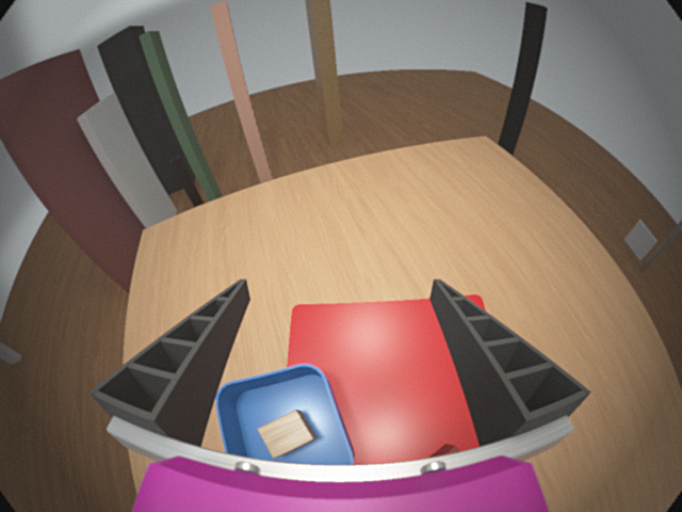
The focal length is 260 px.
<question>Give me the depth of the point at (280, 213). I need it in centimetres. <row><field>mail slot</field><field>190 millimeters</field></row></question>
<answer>It's 50.6 centimeters away.</answer>
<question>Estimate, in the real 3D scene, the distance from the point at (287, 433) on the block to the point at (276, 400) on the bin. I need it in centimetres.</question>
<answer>Just about 5.9 centimeters.</answer>
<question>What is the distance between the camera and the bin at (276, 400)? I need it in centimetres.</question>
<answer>Looks like 29.1 centimeters.</answer>
